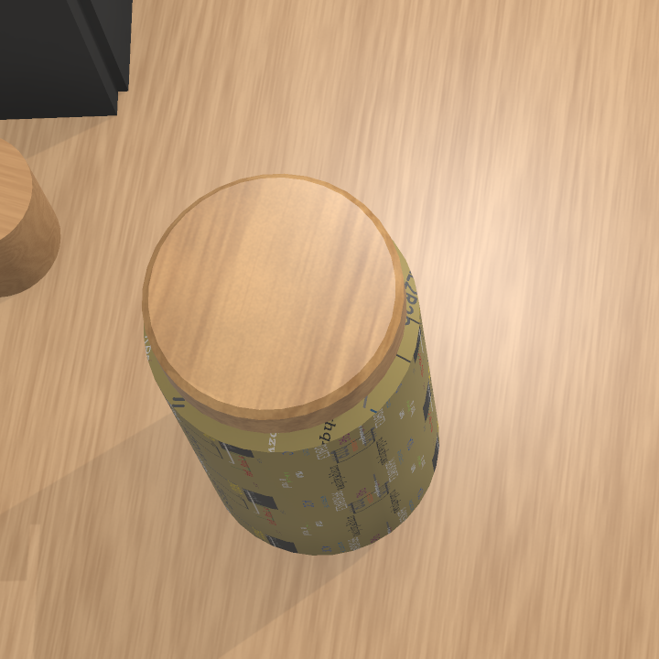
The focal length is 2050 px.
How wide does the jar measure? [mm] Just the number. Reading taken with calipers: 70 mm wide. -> 70
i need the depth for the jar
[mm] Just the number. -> 511
